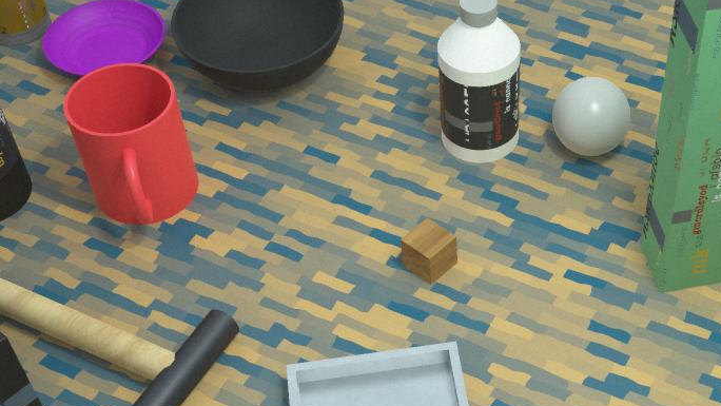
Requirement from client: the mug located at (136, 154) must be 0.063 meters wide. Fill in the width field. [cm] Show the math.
Distance from the camera ≈ 96.3 cm
Endpoints: (81, 161), (183, 127)
Apparent size = √((183 - 81)² + (161 - 127)²) = 108 px
Focal length ≈ 1220 px
Real size = distance from the camera × apparent size / focal length = 96.3 × 108 / 1220 = 8.5 cm
